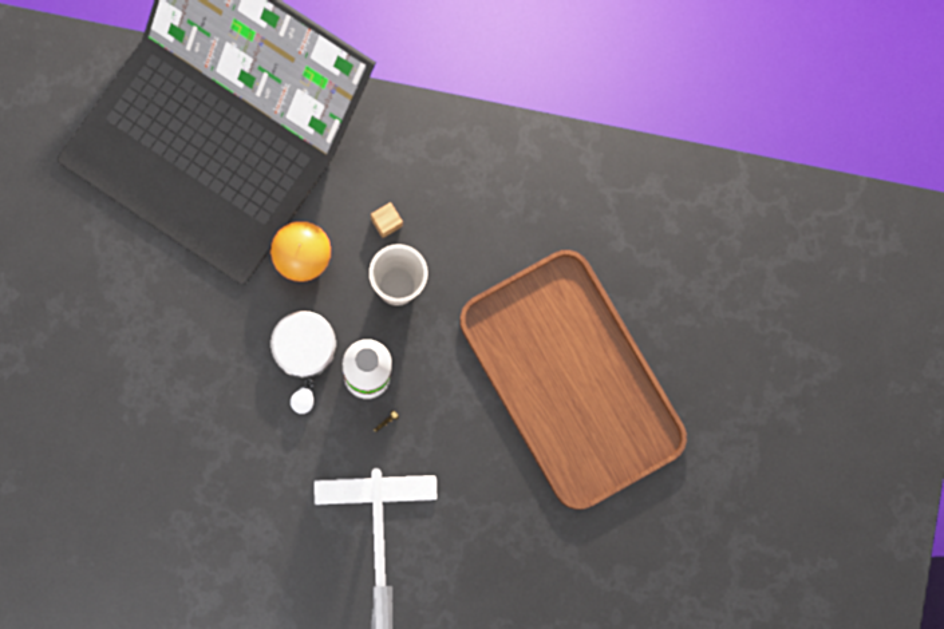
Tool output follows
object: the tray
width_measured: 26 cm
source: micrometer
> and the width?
The answer is 26 cm.
